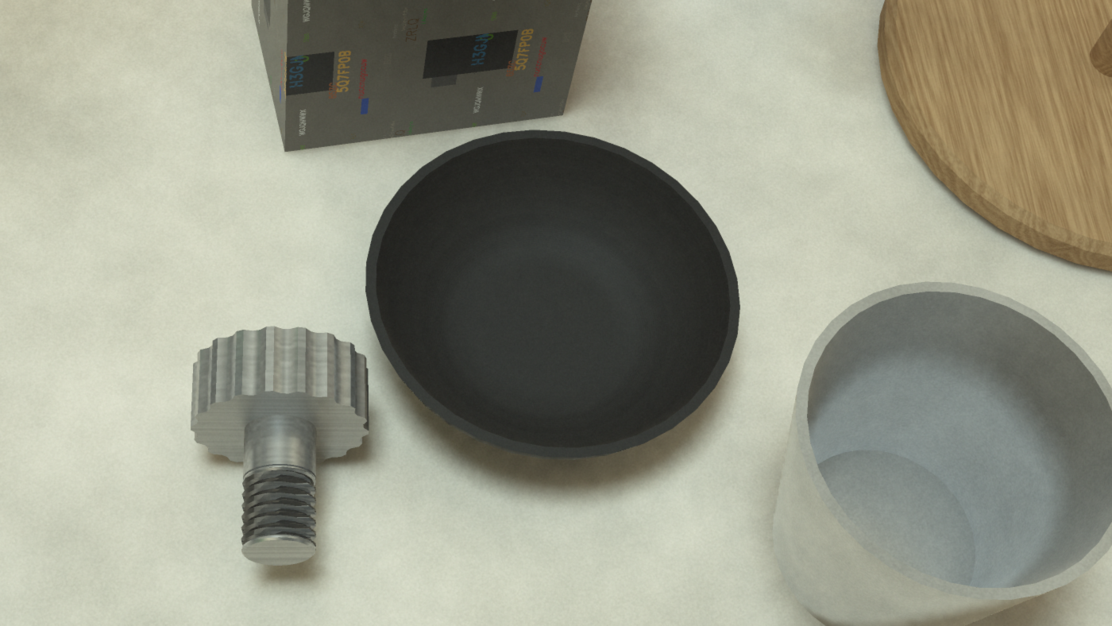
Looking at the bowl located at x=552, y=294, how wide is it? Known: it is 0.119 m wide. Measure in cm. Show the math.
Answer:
Actual span = 11.9 cm (given)
So the width is 11.9 cm.
